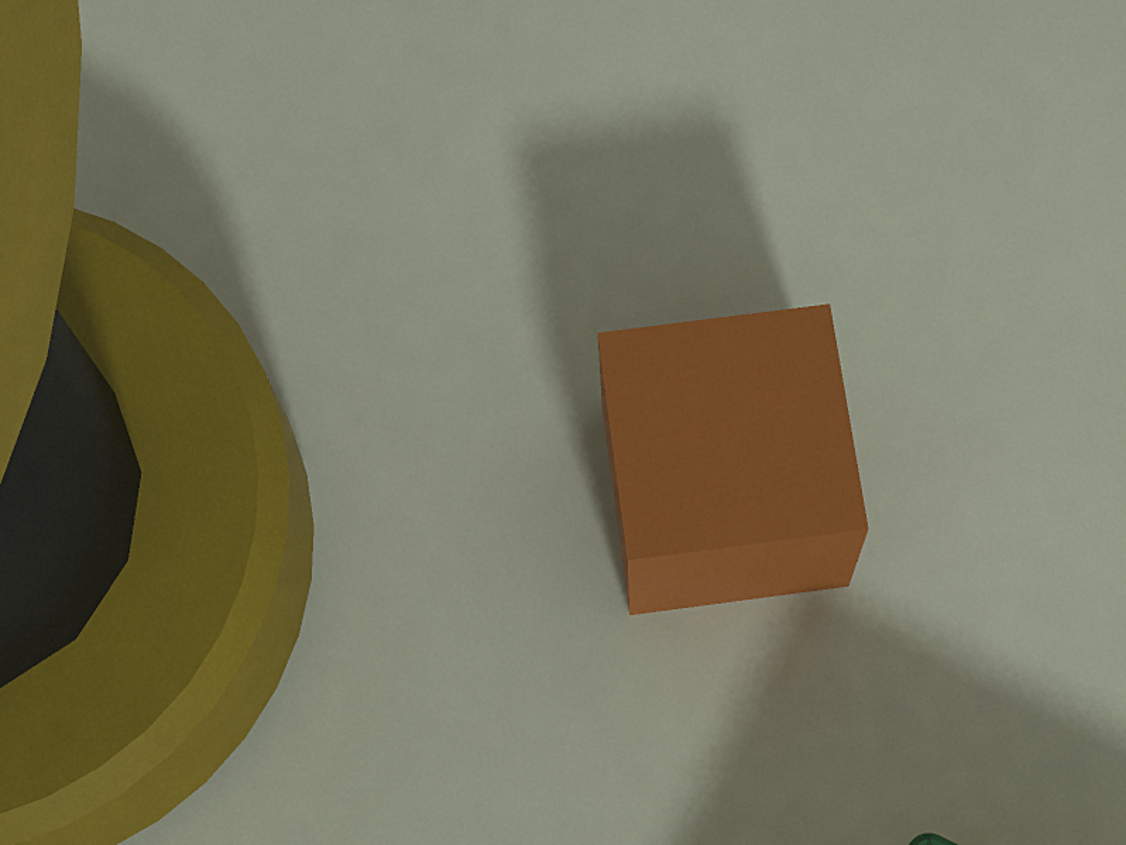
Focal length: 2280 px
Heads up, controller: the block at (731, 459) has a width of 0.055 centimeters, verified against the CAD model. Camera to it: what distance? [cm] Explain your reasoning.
0.055 centimeters can't be right, so I'll go by the picture.
Physical span ≈ 3.7 cm
Edges: (611, 474), (853, 442)
Span in pixels = √((853 − 611)² + (474 − 442)²) = 244 px
Distance from the camera = focal length × physical span / span in pixels = 2280 × 3.7 / 244 = 34.6 cm
